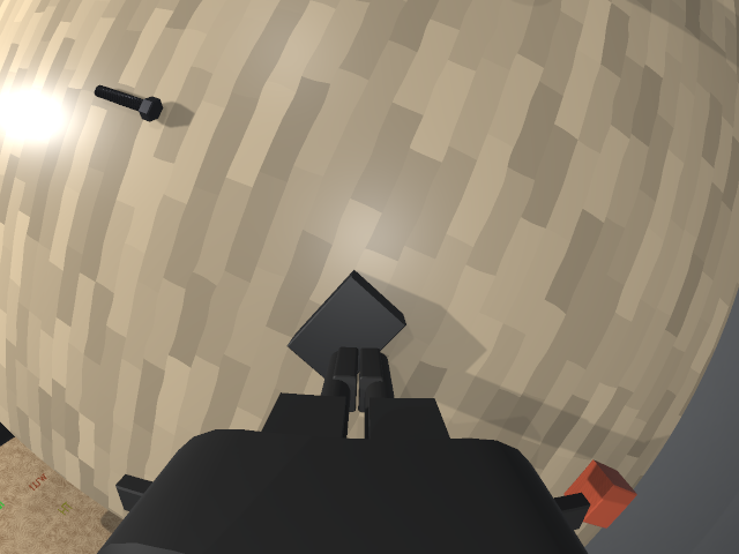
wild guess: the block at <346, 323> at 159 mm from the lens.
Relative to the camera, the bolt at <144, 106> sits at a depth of 161 mm.
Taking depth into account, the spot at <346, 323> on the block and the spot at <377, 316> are 14 mm apart.
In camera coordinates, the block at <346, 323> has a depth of 168 mm.
